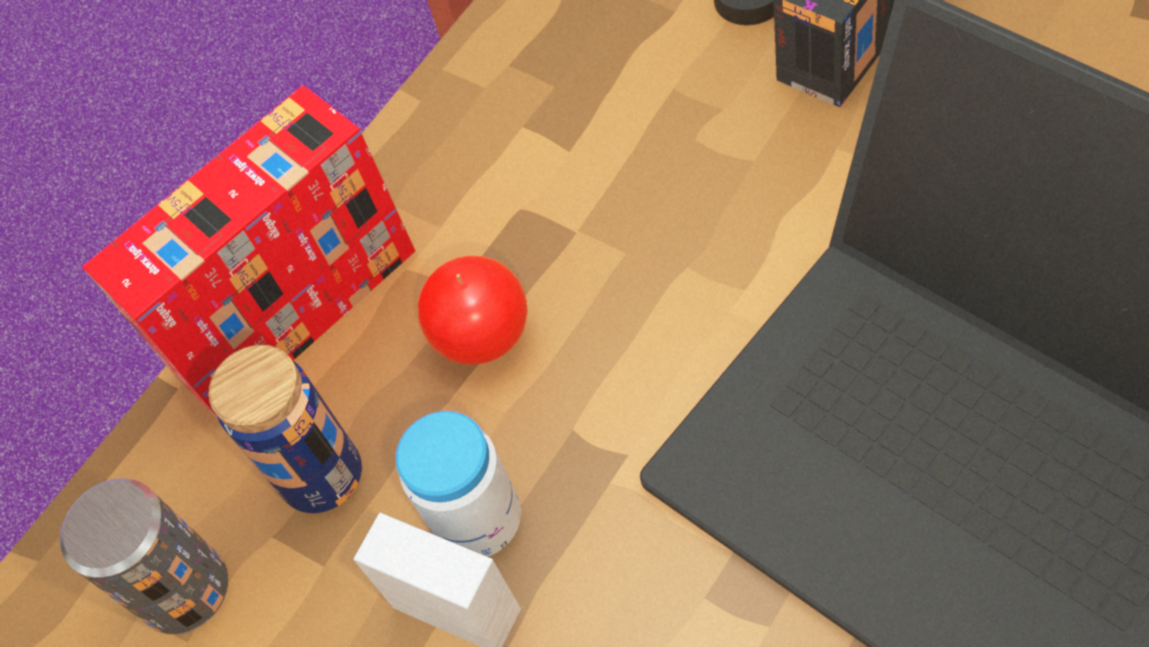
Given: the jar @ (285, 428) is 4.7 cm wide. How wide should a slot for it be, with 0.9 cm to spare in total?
5.6 cm.

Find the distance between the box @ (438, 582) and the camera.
About 63.8 cm.

